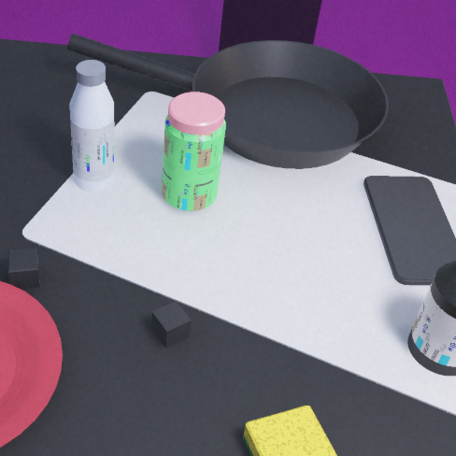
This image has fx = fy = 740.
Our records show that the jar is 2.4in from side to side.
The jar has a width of 2.4in.
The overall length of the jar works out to 5.1in.
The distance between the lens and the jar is 30in.
